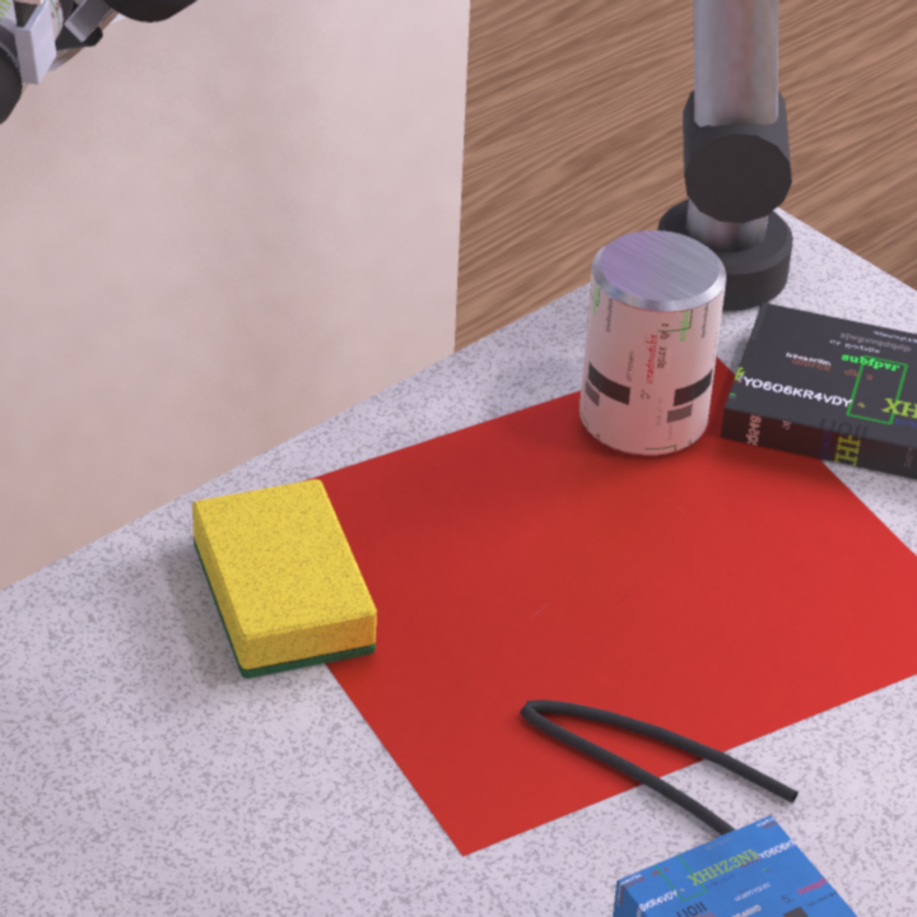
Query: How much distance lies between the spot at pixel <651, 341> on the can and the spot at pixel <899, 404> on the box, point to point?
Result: Around 0.16 meters.
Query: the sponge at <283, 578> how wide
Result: It's about 0.08 meters across.
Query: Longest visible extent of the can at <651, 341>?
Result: 0.13 meters or so.
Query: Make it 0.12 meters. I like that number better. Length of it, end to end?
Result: Roughly 0.13 meters.
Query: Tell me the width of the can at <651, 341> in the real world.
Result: It measures about 0.07 meters.
